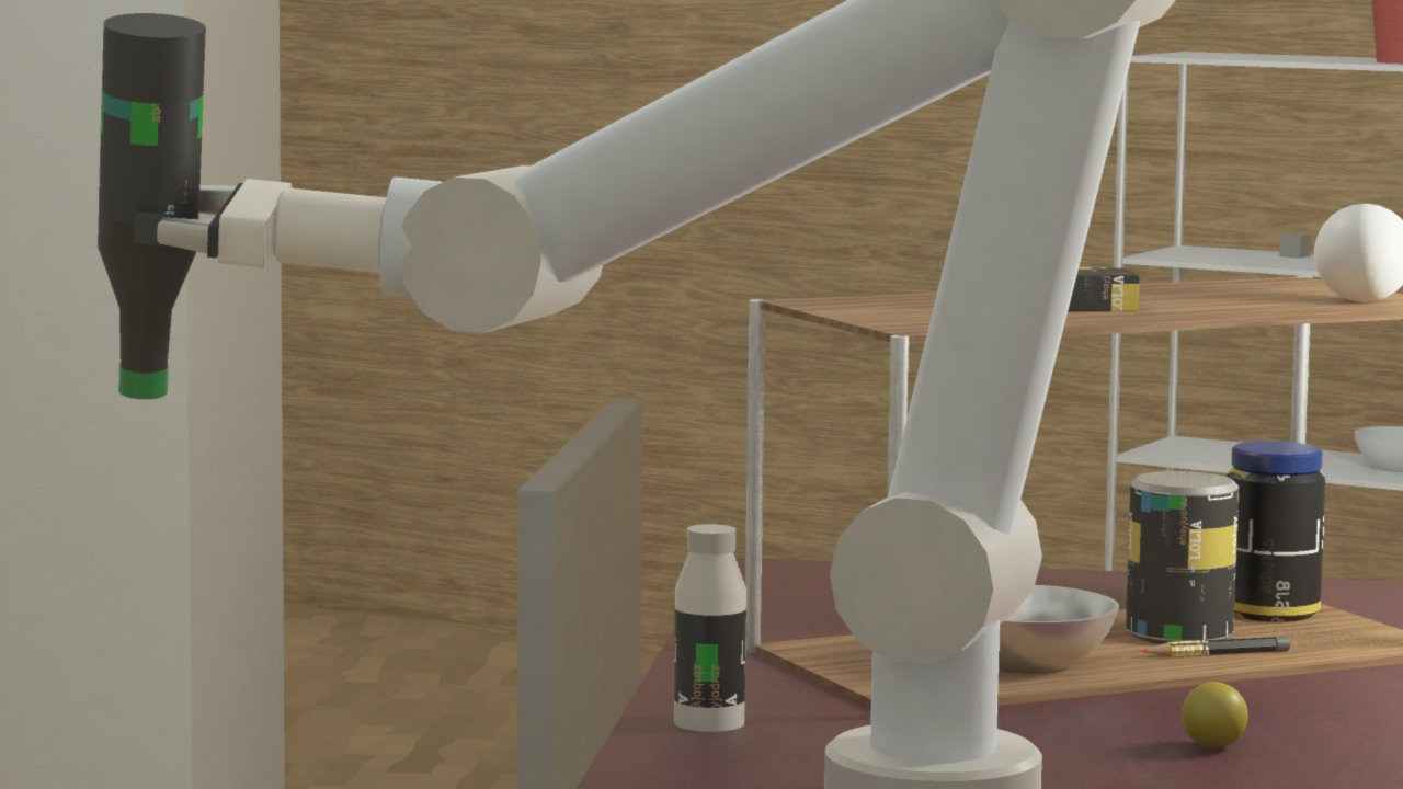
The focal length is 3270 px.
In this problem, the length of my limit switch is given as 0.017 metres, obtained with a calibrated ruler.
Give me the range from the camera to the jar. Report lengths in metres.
2.31 metres

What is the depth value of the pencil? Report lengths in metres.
2.21 metres

